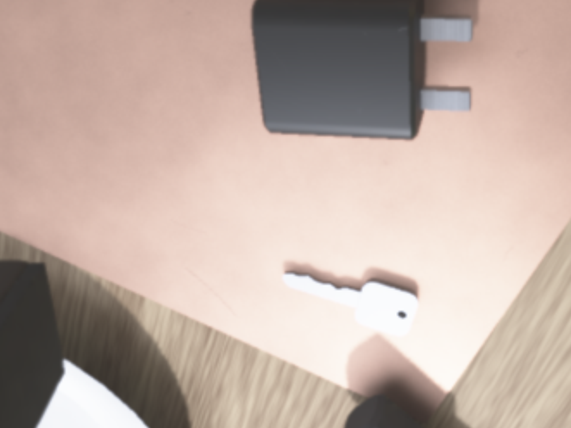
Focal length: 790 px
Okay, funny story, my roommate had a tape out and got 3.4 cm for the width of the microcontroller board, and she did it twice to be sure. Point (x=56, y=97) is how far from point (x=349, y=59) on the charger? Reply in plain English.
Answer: About 11.9 cm apart.
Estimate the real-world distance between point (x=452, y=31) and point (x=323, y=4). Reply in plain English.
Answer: Close to 3.7 cm.
